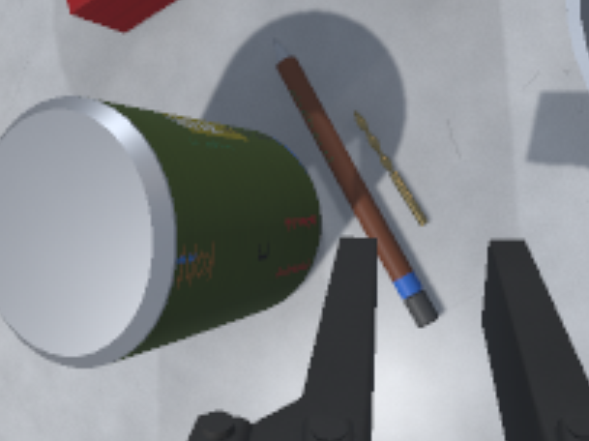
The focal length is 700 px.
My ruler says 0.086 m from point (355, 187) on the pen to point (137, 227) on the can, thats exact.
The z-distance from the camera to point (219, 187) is 0.16 m.
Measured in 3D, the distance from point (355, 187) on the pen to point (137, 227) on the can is 0.086 m.
